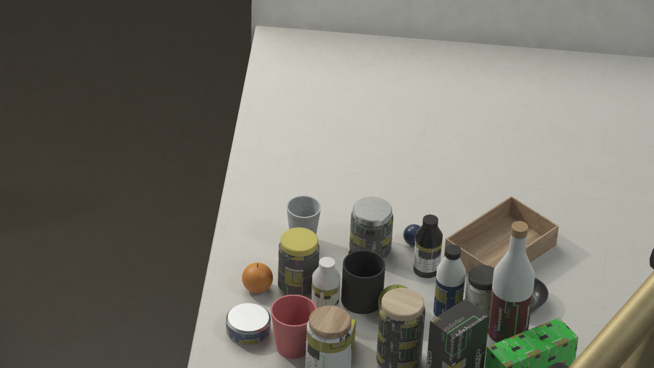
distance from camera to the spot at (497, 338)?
4.16m
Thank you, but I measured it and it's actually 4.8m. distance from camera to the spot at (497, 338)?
4.8m
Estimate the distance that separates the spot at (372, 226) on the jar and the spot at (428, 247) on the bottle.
0.14m
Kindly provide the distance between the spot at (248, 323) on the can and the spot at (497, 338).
0.54m
